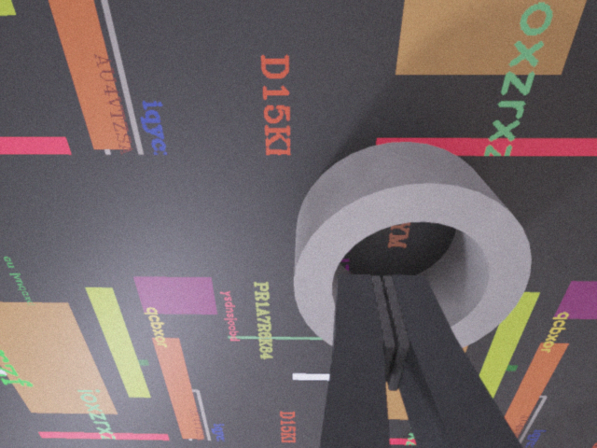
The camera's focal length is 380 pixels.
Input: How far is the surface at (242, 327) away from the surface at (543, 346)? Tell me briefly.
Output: Going straight from the surface at (242, 327) to the surface at (543, 346) covers 8.6 in.
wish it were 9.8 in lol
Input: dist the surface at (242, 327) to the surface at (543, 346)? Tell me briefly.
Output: The distance from the surface at (242, 327) to the surface at (543, 346) is 8.6 in.
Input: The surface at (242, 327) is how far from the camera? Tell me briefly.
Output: The surface at (242, 327) is at a depth of 10.9 in.
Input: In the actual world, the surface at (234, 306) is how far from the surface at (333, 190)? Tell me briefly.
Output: From the surface at (234, 306) to the surface at (333, 190) it is 4.9 in.
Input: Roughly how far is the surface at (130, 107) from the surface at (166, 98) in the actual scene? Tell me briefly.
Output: Measured point to point, the surface at (130, 107) and the surface at (166, 98) are 0.8 in apart.
